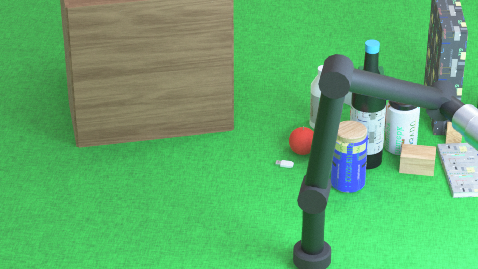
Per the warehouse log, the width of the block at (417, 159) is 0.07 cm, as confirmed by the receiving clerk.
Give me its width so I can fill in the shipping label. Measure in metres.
It looks closer to 0.07 m, so I'd double-check that 0.07 cm.

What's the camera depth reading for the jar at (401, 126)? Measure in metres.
around 3.04 m

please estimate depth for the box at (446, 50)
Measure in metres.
around 3.03 m

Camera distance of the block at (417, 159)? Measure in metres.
around 3.01 m

